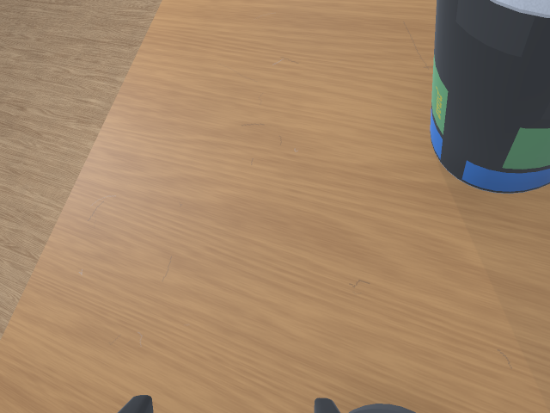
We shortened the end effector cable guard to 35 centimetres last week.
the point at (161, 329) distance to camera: 23 centimetres
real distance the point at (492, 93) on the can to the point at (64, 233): 25 centimetres
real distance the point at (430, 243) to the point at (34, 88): 184 centimetres
